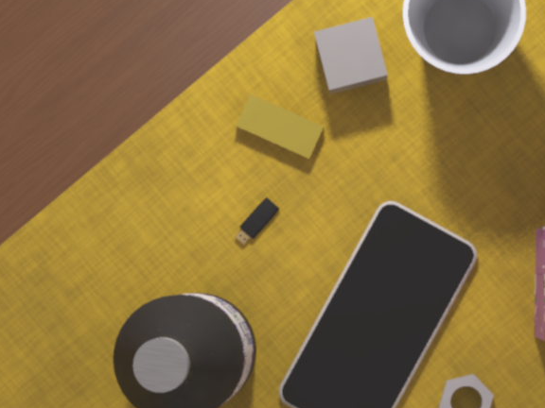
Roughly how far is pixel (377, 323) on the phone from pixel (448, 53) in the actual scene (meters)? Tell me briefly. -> About 0.19 meters.
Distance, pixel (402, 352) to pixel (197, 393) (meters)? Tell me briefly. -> Around 0.24 meters.
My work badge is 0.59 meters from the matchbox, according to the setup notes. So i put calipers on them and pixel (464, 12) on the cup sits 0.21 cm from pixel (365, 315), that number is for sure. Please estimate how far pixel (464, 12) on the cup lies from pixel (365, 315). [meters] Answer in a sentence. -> I think there's been a mix-up: it looks like 0.21 meters, not 0.21 cm.
